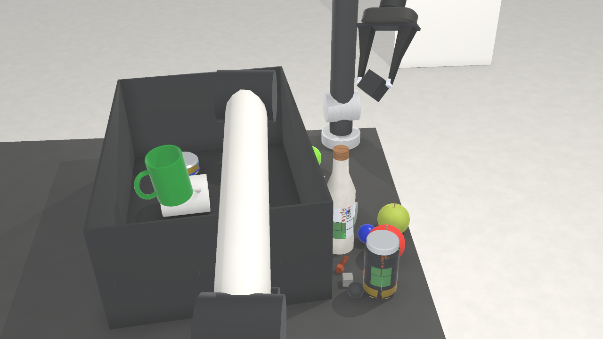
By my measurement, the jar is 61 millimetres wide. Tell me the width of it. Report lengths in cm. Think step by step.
True span = 6.1 cm, as given
So the width is 6.1 cm.
